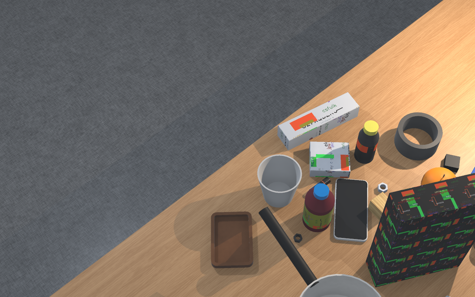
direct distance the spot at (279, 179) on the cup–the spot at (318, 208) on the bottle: 0.16 m.
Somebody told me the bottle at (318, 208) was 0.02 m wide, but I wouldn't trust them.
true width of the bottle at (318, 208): 0.06 m.
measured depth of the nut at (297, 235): 1.42 m.
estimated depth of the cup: 1.49 m.
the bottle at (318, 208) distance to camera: 1.36 m.
